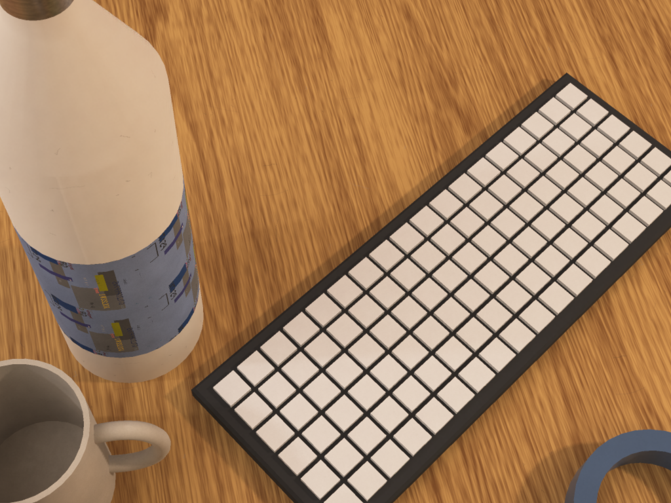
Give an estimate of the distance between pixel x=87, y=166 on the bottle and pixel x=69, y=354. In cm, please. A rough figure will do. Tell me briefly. Somewhere around 24 cm.
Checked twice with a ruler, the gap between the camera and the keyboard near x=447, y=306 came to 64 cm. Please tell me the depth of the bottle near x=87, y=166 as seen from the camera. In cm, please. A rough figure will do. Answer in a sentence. The depth is 42 cm.
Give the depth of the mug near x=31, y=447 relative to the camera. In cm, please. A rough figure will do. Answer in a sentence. The camera is 60 cm from the mug near x=31, y=447.
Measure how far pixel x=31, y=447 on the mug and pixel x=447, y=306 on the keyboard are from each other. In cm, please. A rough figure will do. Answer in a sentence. I get 27 cm.
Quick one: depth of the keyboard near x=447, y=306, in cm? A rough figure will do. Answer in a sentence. The depth is 64 cm.
